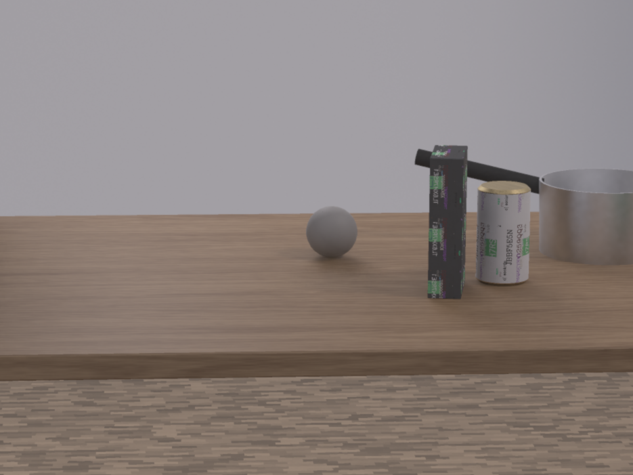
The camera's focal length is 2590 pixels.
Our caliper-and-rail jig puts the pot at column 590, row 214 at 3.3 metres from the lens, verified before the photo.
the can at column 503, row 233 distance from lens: 3.18 metres
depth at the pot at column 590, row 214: 3.3 metres
